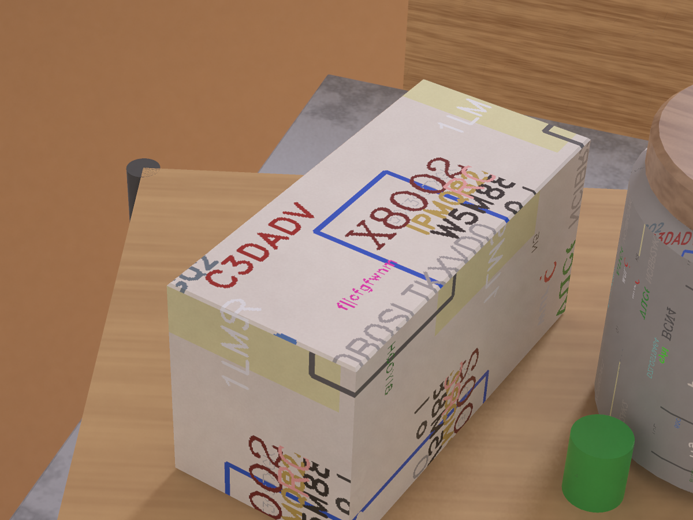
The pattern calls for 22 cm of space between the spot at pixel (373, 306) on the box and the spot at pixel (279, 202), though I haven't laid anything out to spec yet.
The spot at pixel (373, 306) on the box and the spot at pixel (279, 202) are 6 cm apart.
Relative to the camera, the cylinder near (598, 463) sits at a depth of 46 cm.
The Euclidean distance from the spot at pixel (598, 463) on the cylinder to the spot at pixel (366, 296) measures 9 cm.
